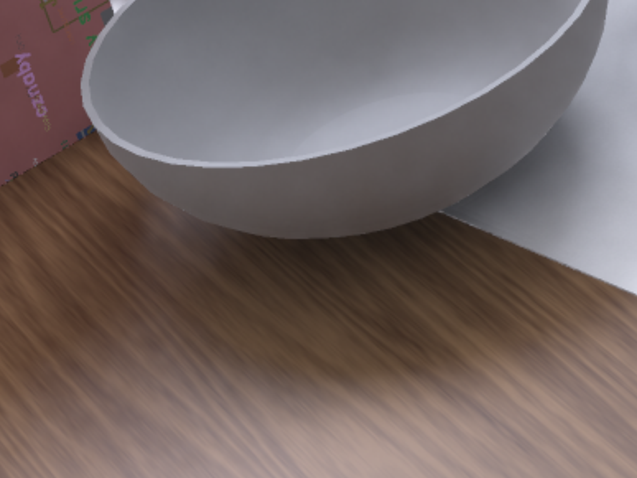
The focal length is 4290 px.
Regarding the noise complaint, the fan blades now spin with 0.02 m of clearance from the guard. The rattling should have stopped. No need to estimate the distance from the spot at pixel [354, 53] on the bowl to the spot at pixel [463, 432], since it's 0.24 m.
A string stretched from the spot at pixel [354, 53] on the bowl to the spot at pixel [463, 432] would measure 0.24 m.
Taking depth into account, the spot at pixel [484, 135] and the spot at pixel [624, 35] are 0.14 m apart.
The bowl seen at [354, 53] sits 1.56 m from the camera.
